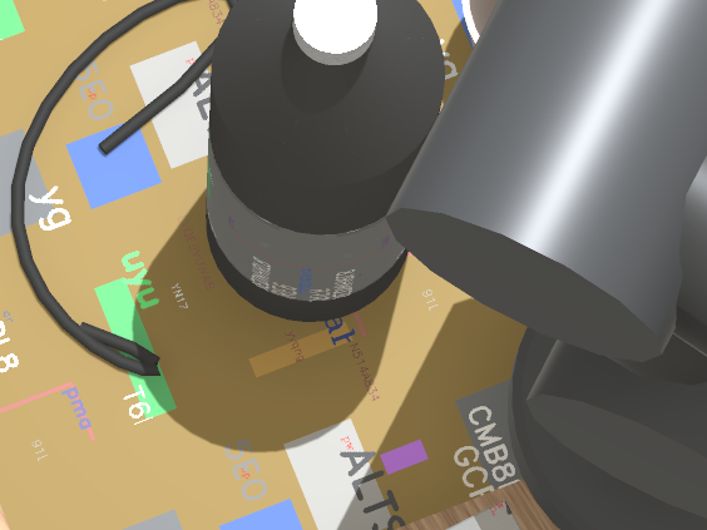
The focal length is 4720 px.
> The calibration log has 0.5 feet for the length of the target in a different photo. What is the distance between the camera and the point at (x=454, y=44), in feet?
approximately 6.6 feet
